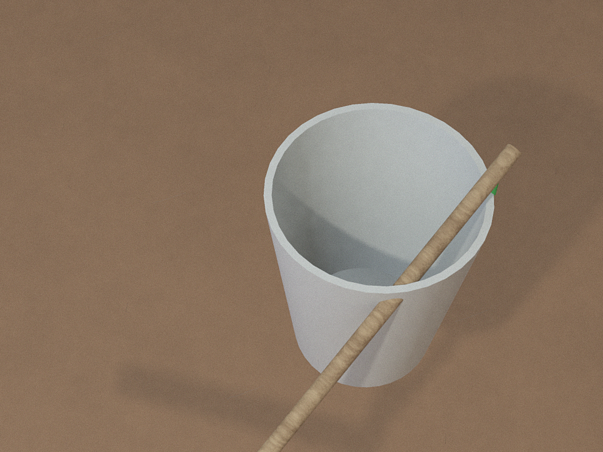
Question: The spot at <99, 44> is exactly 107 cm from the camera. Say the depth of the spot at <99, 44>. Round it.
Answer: 107 cm.

